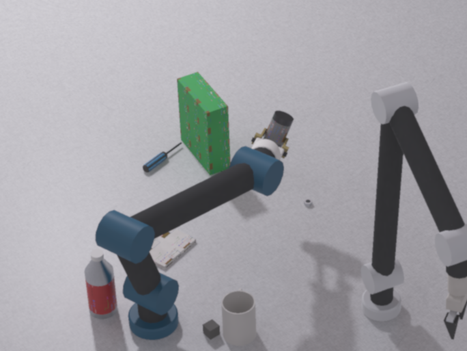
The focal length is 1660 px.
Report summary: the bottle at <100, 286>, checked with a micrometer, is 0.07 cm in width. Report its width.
About 0.07 m, going by the photo. Is 0.07 cm a typo?

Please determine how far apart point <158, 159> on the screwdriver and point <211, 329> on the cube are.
Roughly 0.65 m.

